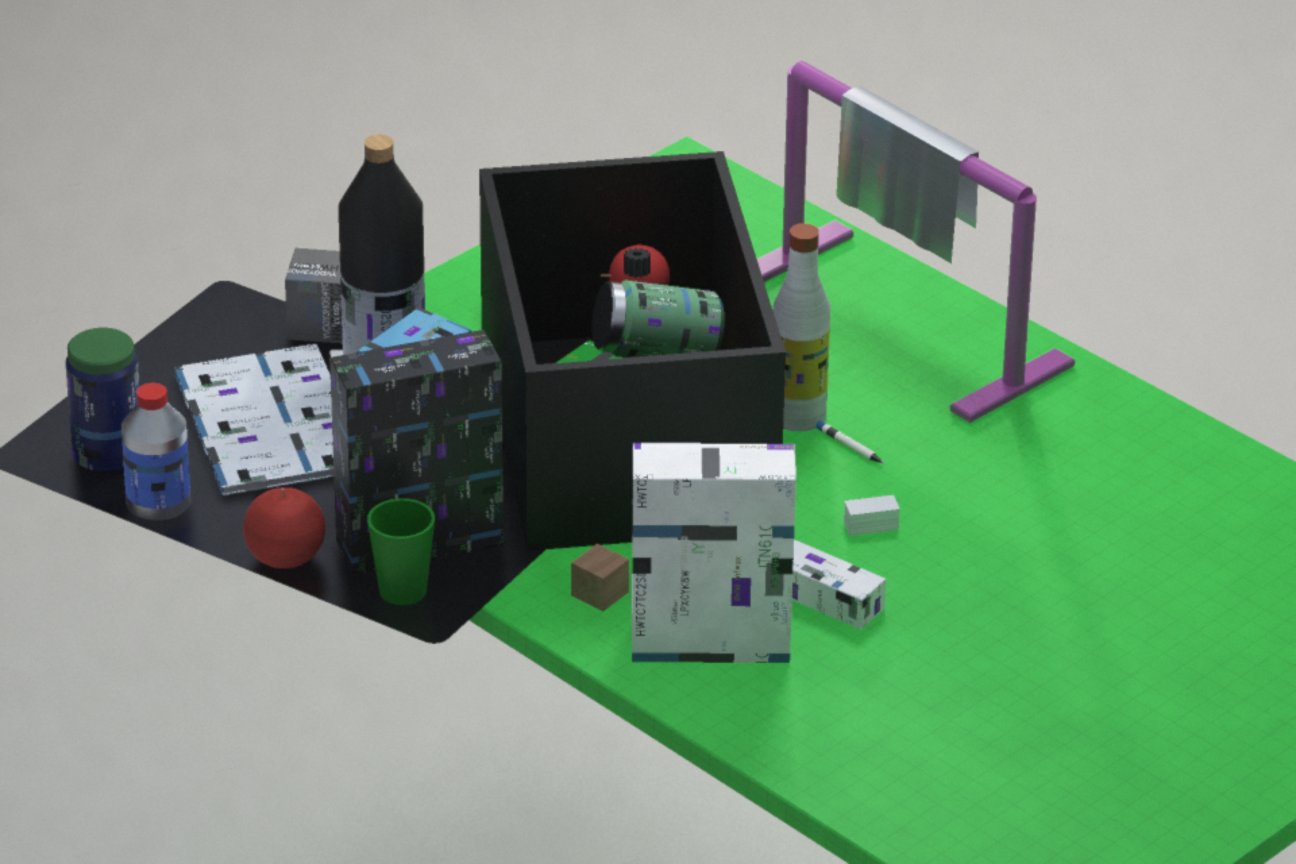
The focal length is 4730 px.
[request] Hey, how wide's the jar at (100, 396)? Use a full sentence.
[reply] In reality, the jar at (100, 396) is 0.07 m wide.
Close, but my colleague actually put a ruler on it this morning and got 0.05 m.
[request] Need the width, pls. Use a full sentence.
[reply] The width of the jar at (100, 396) is 0.05 m.
